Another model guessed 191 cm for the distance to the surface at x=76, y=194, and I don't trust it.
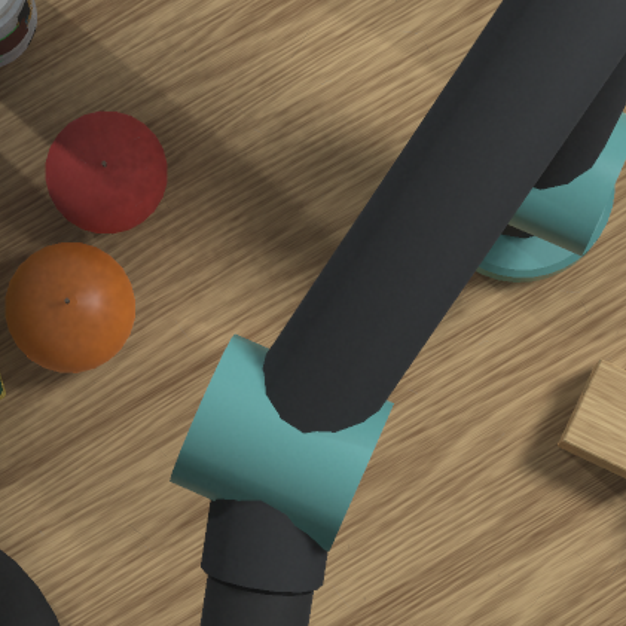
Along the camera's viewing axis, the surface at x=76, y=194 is 242 cm out.
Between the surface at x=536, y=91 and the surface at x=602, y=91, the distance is 14 cm.
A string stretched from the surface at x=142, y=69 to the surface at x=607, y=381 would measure 33 cm.
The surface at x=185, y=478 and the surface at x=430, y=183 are 21 cm apart.
